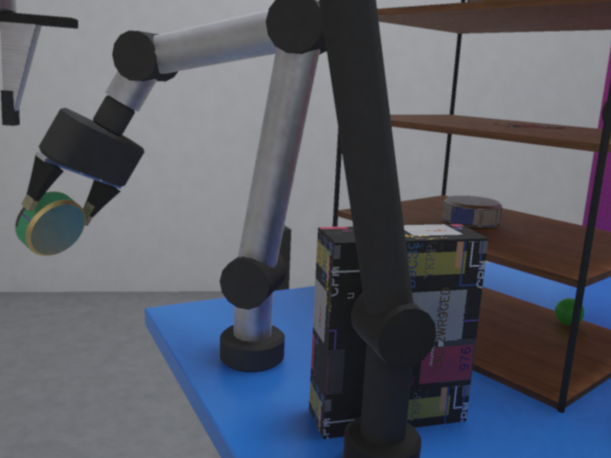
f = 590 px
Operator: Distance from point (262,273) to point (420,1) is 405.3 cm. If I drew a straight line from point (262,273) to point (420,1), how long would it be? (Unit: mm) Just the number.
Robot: 4053
